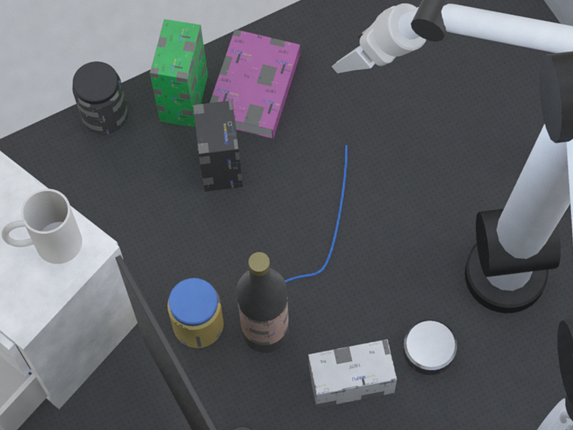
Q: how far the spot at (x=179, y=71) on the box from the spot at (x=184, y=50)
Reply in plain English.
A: Roughly 0.04 meters in a straight line.
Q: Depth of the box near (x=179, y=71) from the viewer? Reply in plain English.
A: It's roughly 2.29 meters from the lens.
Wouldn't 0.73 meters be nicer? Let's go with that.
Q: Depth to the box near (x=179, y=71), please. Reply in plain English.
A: Somewhere near 2.29 meters.
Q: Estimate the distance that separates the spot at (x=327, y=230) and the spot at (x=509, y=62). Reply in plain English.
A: About 0.46 meters, straight-line.
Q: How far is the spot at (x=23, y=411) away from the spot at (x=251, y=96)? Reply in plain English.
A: About 0.66 meters.
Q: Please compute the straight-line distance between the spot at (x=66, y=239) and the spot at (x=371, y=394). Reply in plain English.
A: It's about 0.57 meters.
